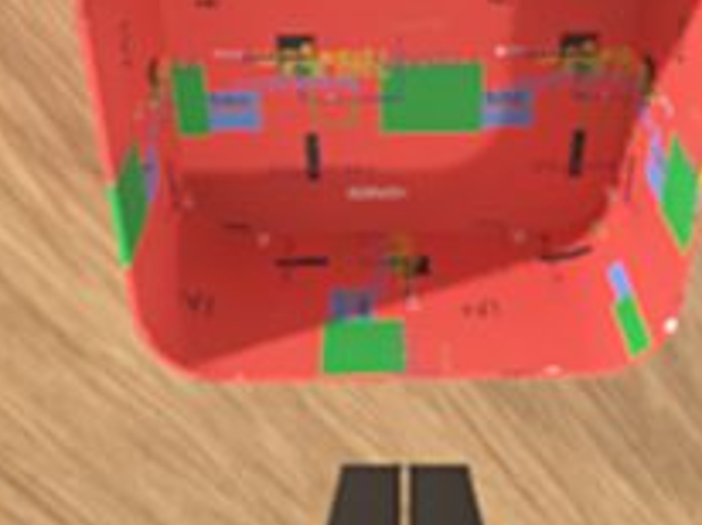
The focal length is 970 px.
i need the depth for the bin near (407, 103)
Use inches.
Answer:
13.3
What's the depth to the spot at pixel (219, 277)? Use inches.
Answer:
13.4
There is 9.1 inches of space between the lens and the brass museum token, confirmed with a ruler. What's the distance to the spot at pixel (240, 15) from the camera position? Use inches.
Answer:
12.7
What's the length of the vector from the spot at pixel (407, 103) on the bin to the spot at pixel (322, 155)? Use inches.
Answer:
1.4
